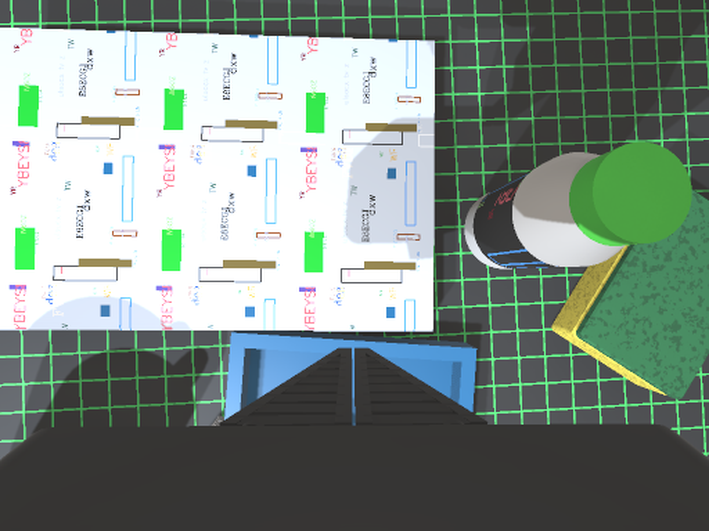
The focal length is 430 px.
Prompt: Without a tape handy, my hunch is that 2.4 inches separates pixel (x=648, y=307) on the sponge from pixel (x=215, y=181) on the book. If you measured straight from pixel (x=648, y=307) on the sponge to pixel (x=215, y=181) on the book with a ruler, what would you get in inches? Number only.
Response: 8.4

